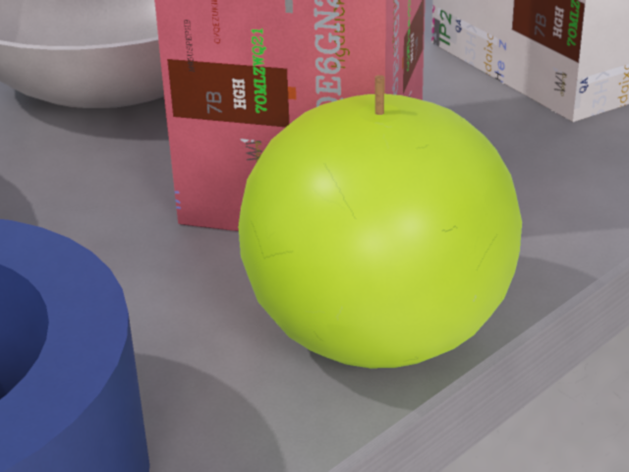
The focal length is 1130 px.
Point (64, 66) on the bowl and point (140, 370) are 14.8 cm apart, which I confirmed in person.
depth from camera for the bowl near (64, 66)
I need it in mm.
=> 420 millimetres.
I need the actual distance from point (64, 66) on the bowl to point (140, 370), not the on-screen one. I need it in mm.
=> 148 millimetres.
